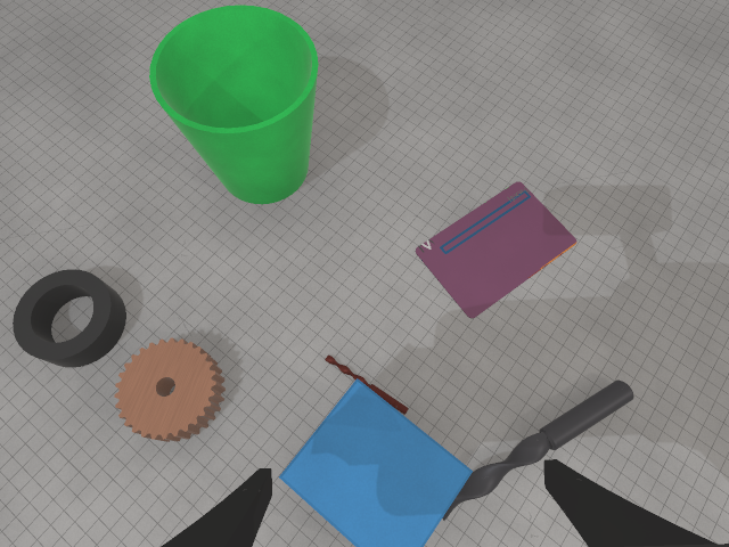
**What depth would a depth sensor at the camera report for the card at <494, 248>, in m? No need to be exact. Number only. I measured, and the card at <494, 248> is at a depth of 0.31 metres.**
0.31

